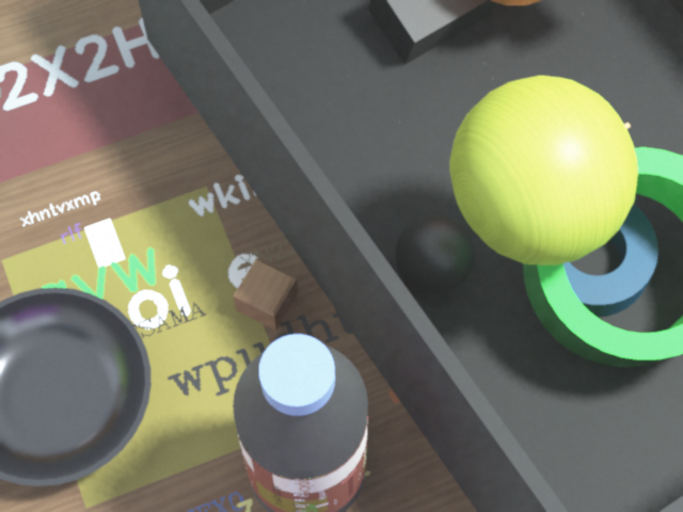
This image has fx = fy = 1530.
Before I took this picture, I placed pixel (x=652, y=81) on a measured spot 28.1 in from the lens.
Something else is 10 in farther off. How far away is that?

That would be 38.1 in.

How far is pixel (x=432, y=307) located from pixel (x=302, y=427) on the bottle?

5.9 in

